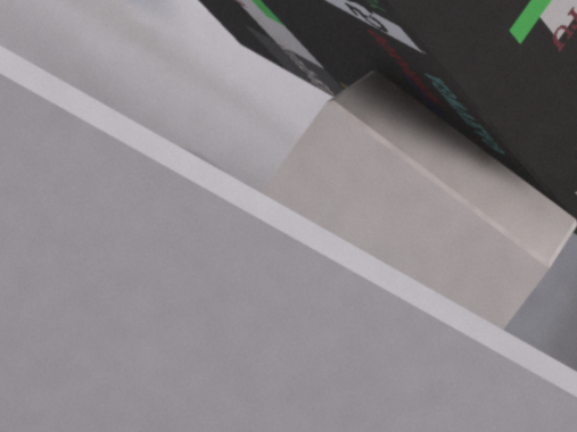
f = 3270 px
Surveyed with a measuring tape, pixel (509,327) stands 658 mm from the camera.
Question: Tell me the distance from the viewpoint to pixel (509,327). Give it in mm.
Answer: 658 mm

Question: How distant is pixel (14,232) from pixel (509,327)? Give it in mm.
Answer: approximately 297 mm

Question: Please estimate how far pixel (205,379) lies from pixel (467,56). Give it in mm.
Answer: approximately 161 mm

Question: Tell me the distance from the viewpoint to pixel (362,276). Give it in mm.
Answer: approximately 385 mm

